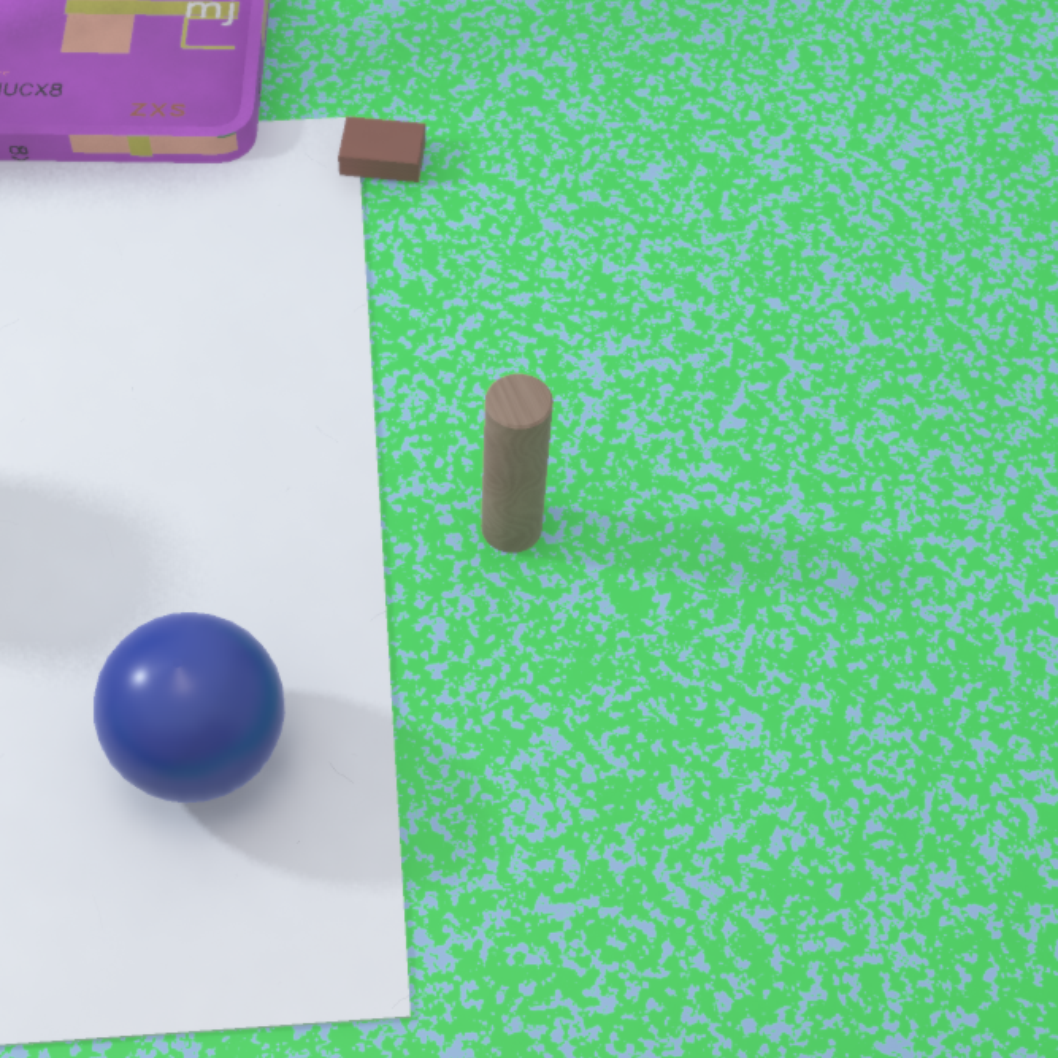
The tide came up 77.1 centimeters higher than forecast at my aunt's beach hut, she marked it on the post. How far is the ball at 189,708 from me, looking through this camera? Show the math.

Actual size ≈ 6.5 cm
Opposite edges: (94, 707), (284, 707)
Size in the image = 284 - 94 = 190 px
Focal length ≈ 1800 px
Distance = focal length × actual size / size in the image = 1800 × 6.5 / 190 = 61.6 cm
